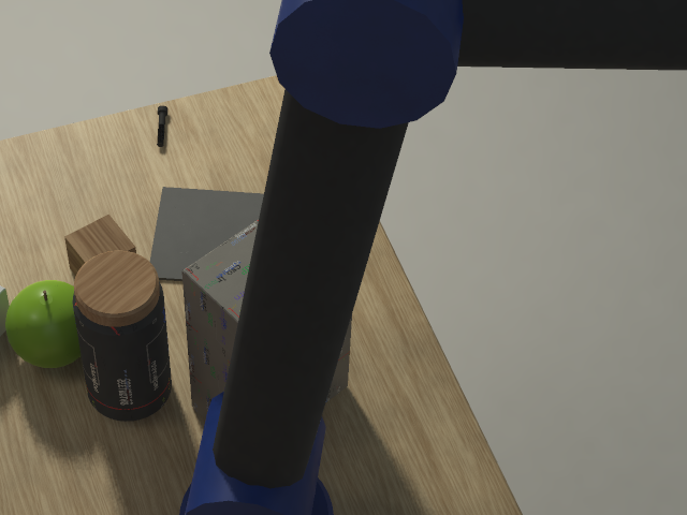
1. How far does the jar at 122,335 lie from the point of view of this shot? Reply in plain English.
The depth is 1160mm.
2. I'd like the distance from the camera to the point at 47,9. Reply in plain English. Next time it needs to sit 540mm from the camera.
The camera is 2408mm from the point at 47,9.
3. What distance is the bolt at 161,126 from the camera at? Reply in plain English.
It's 1439mm away.
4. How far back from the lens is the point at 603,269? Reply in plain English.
Approximately 2137mm.
